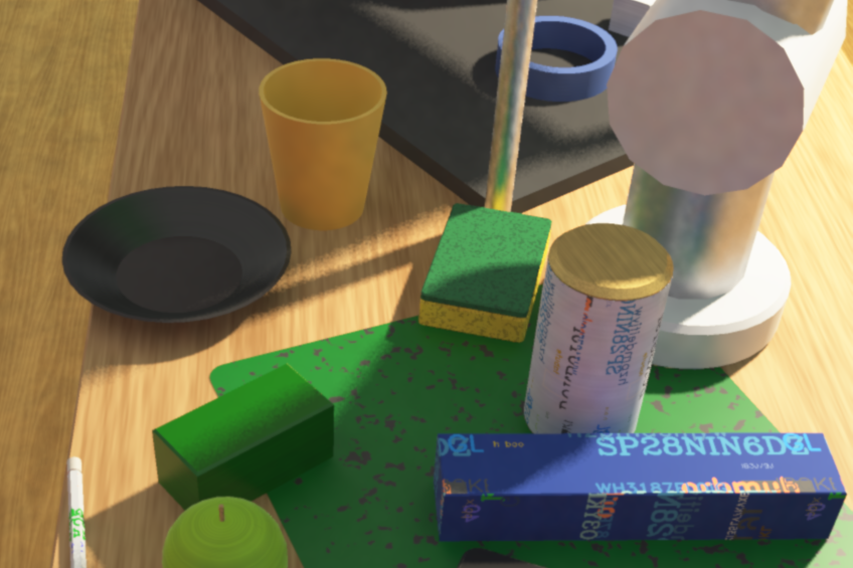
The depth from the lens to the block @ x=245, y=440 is 694 mm.
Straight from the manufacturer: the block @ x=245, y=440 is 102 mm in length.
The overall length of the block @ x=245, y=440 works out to 102 mm.
